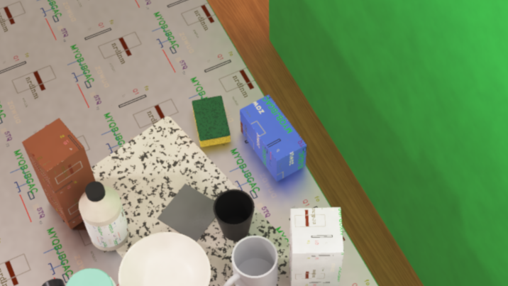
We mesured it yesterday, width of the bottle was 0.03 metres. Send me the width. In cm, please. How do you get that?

Real size = 3.0 cm (as stated)
There's nothing to calculate: the width is 3.0 cm.
